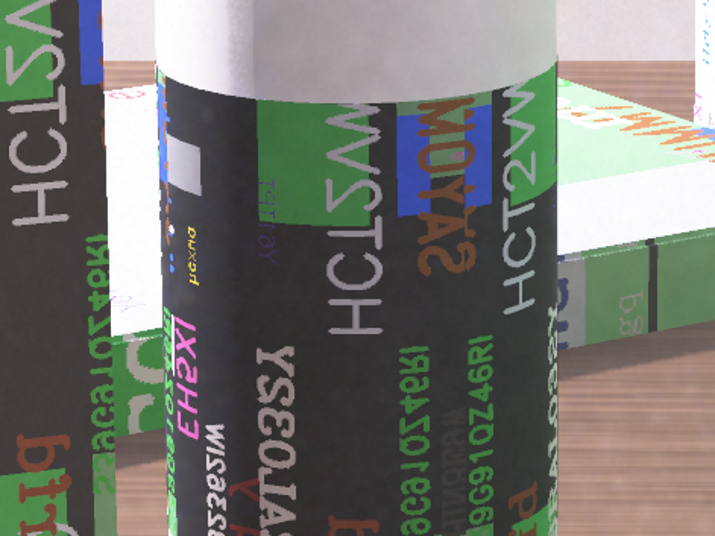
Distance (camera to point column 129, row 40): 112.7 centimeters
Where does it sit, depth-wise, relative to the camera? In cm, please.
112.7 cm
